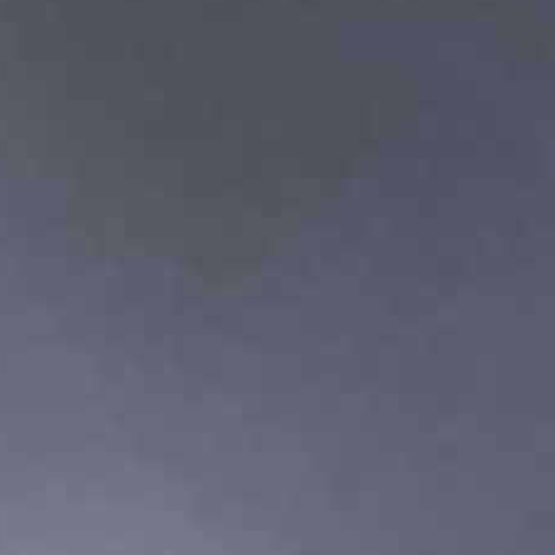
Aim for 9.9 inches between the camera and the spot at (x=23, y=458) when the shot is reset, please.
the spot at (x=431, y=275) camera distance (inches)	7.7
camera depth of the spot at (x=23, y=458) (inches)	8.2
